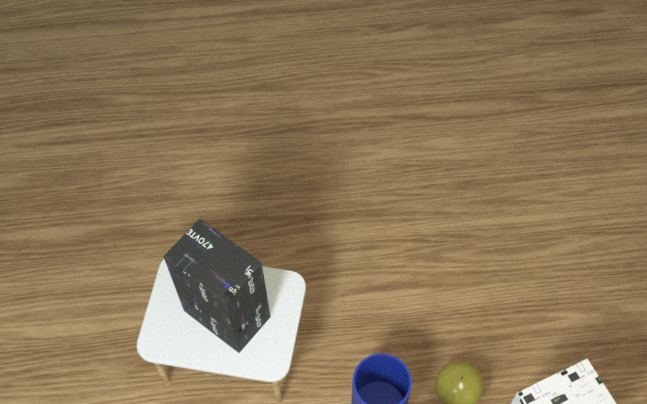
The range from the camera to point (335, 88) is 59 inches.
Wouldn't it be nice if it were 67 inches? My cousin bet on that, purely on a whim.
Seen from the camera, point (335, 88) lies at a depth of 59 inches.
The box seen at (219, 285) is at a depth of 40 inches.
